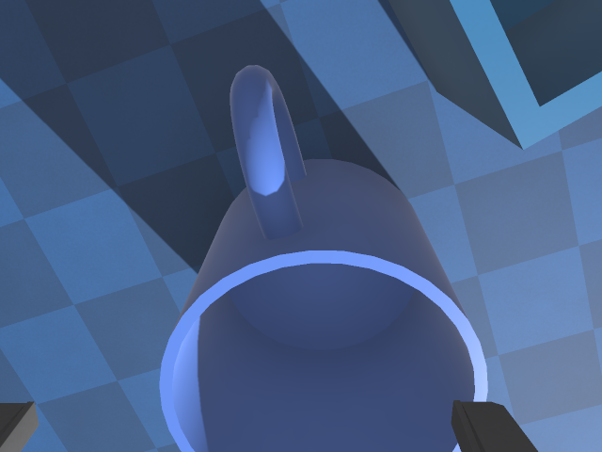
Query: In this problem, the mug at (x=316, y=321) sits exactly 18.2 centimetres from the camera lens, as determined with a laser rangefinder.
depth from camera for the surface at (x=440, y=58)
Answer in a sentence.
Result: That's 11.9 centimetres.
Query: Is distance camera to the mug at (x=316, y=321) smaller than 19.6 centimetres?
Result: yes
